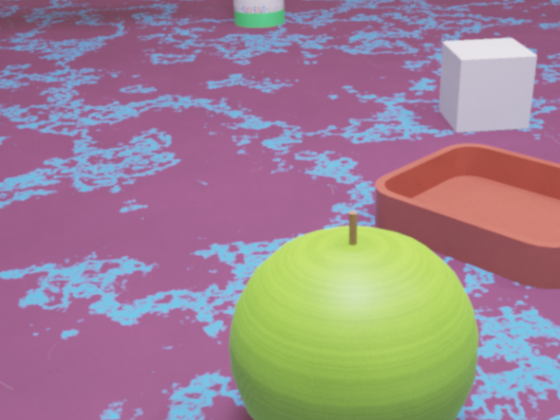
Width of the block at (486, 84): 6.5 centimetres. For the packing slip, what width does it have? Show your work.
True size = 6.5 cm (as stated)
No estimate is needed, so the answer is 6.5 cm.
